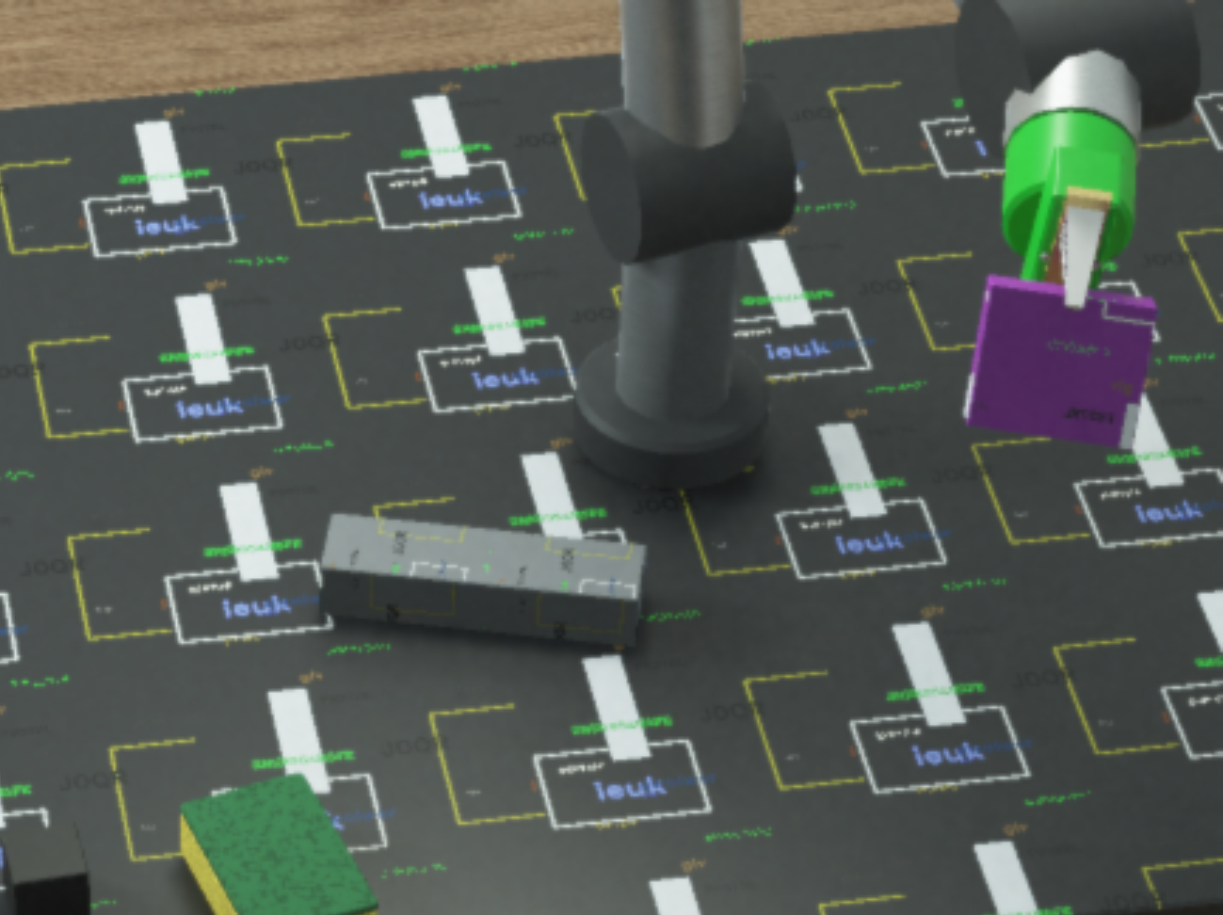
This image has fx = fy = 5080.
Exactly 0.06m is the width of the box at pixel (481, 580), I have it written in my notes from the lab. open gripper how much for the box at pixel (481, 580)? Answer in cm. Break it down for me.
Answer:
Real span = 6.0 cm (as stated)
Answer: 6.0 cm
